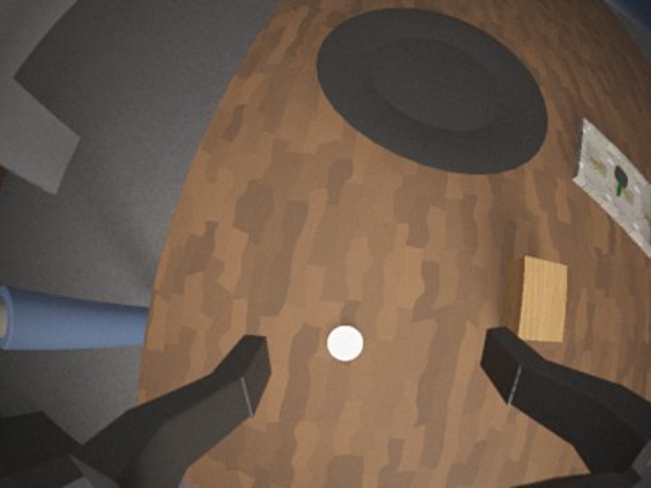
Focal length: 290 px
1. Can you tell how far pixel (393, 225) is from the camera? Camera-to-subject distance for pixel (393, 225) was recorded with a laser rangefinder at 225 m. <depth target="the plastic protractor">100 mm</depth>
About 225 mm, going by the photo. Is 225 m a typo?
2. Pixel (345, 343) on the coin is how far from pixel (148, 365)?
Estimated: 176 mm.
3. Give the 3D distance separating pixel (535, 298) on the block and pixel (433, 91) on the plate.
Estimated: 221 mm.
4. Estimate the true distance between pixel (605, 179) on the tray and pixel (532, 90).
~143 mm
